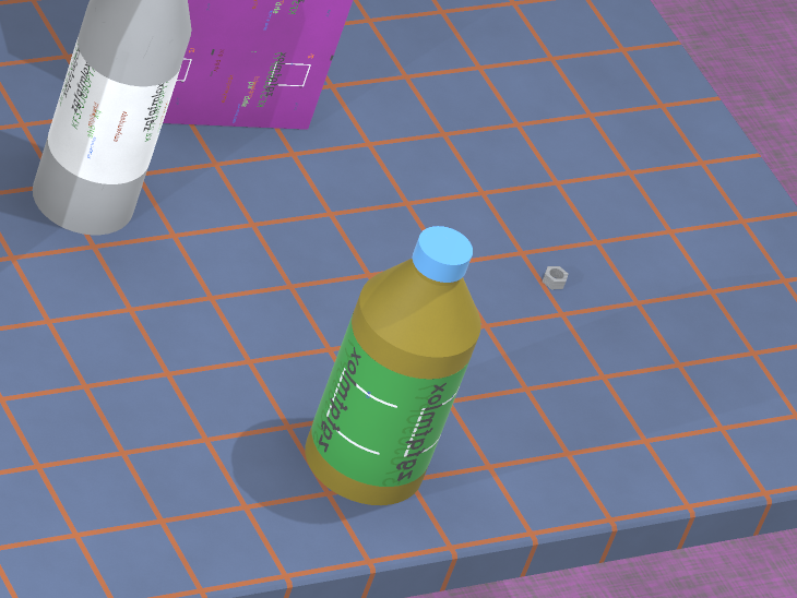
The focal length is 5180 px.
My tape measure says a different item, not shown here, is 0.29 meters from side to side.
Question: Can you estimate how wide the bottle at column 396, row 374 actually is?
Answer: Approximately 0.07 meters.

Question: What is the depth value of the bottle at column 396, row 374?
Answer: Approximately 2.79 meters.

